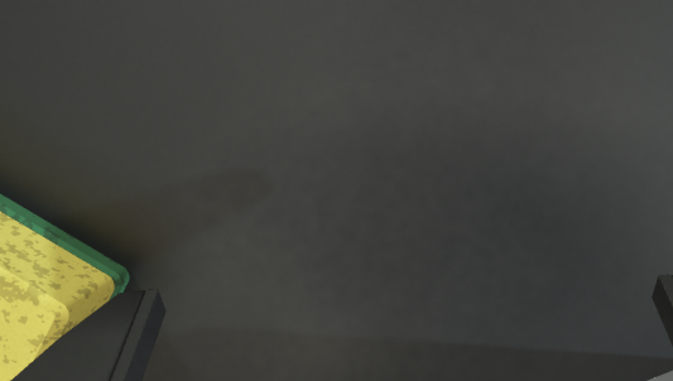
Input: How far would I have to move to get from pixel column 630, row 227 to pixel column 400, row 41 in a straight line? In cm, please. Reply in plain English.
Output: About 6.7 centimetres, straight-line.
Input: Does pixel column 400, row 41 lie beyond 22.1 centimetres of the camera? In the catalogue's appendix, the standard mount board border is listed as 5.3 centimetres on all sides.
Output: no
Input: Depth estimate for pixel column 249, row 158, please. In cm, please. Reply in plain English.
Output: It's about 15.8 centimetres away.
